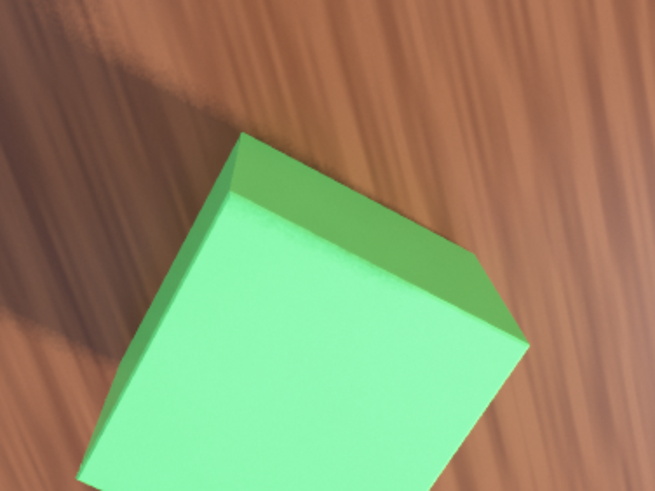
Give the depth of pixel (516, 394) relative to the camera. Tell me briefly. Roughly 7.8 inches from the viewpoint.
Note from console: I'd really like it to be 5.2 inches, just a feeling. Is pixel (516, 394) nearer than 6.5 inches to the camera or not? no
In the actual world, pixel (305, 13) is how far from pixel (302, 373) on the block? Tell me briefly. Estimated: 2.8 inches.
